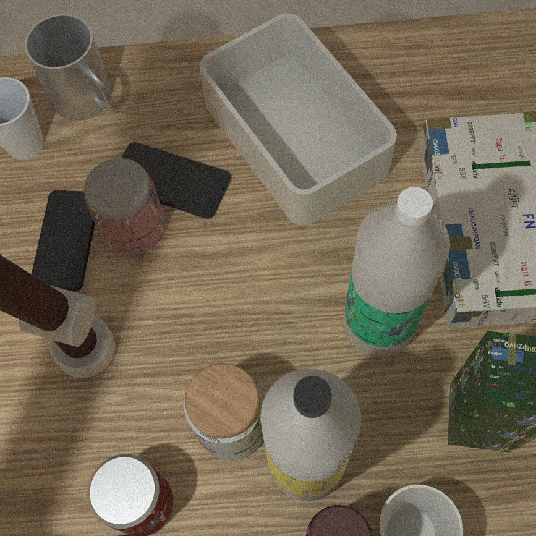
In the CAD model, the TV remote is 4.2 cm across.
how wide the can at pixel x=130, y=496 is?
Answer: approx. 7.2 cm
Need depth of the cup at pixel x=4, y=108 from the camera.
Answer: approx. 104.5 cm
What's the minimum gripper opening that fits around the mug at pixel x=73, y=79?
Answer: approx. 8.6 cm
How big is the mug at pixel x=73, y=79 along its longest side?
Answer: approx. 14.2 cm
